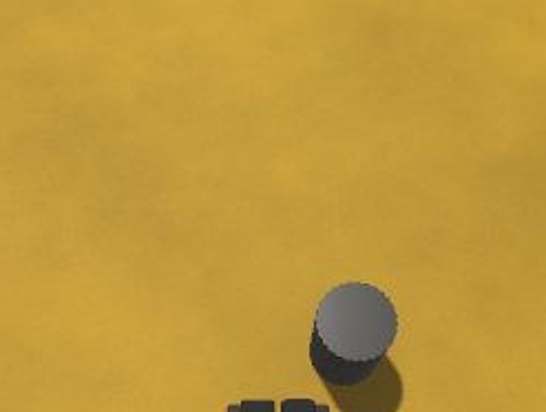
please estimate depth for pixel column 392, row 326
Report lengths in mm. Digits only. 146
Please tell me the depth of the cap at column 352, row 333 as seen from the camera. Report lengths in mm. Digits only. 145
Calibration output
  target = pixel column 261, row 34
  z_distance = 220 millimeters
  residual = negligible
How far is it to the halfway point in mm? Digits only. 110
